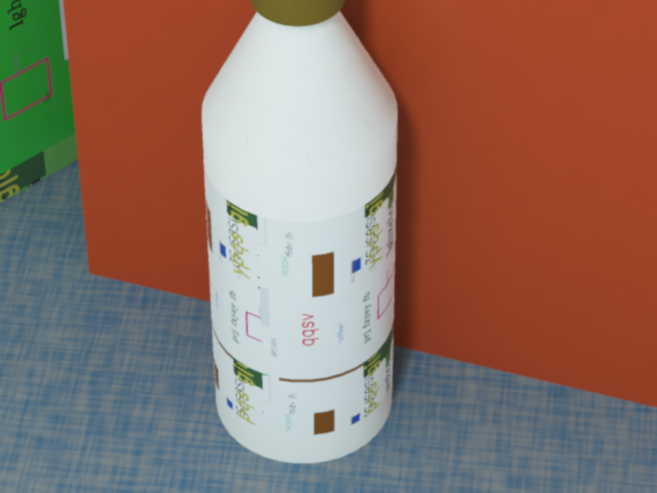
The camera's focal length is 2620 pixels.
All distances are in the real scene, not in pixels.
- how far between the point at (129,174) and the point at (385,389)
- 12.3 cm
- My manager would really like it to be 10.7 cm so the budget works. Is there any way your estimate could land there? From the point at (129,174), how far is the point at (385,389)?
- 12.3 cm
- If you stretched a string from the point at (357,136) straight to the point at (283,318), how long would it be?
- 7.8 cm
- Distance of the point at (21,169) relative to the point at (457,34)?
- 23.5 cm
